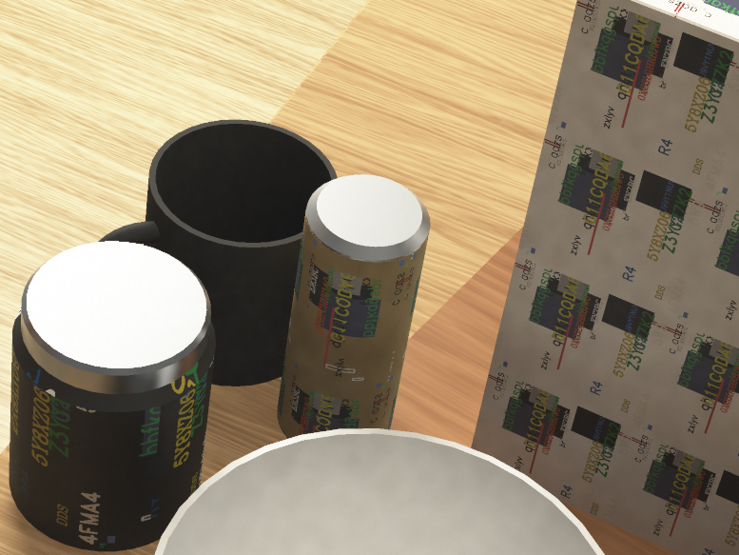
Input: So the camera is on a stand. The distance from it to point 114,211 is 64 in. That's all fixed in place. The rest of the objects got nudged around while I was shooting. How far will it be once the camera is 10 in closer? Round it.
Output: 54 in
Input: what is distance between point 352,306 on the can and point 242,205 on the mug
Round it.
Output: 5 in
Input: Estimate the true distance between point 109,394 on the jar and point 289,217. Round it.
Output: 6 in
